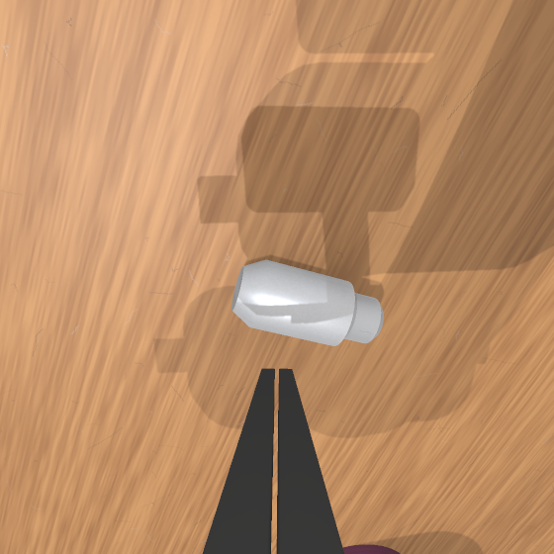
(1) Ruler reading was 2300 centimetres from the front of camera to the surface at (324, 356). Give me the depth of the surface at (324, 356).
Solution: 2300 centimetres can't be right. It looks like about 15.9 centimetres.
